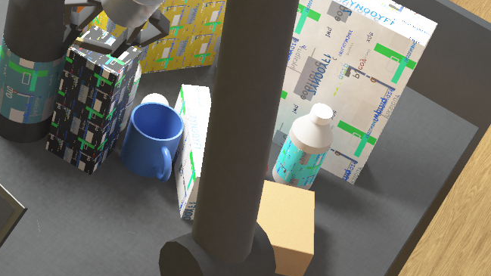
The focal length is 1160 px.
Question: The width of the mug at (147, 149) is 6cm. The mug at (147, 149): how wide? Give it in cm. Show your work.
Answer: True size = 6.0 cm (from the question)
Answer: 6.0 cm
